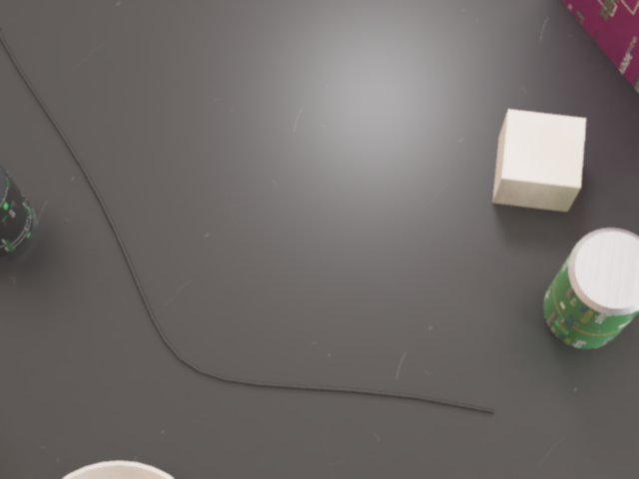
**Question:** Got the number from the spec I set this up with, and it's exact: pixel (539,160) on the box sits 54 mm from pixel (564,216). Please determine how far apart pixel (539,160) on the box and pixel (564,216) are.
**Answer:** 54 mm

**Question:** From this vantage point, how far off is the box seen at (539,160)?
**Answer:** ~746 mm

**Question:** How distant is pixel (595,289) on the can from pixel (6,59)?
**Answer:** ~406 mm

